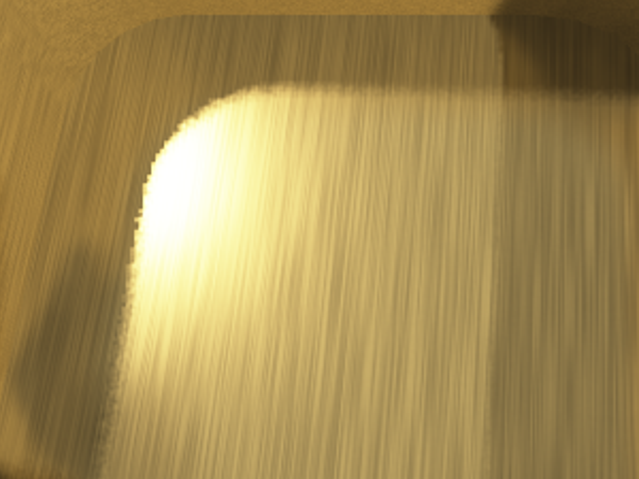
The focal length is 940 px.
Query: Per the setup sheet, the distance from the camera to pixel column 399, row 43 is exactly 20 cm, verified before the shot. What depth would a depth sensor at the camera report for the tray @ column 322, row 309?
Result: The depth is 18.6 cm.
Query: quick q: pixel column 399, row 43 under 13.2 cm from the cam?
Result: No.
